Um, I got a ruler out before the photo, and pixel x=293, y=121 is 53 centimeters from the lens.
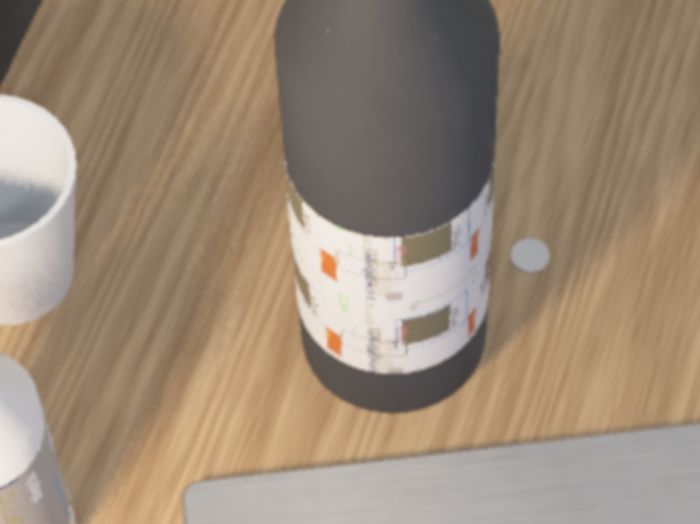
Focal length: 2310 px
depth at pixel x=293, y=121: 53 centimeters.
